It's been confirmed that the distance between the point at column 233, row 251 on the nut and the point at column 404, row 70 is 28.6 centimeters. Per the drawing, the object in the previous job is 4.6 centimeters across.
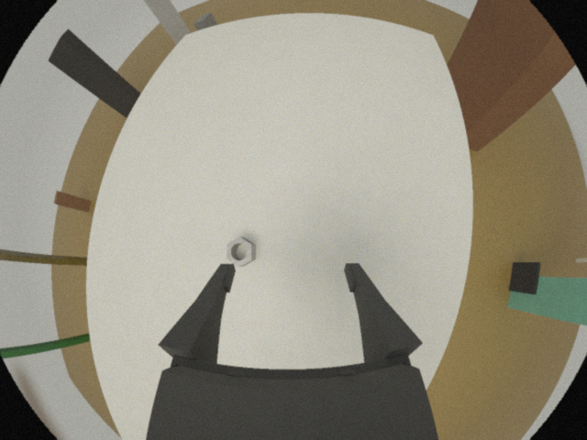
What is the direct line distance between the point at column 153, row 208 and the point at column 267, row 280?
15.5 centimeters
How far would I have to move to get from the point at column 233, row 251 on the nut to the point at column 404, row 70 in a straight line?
28.6 centimeters
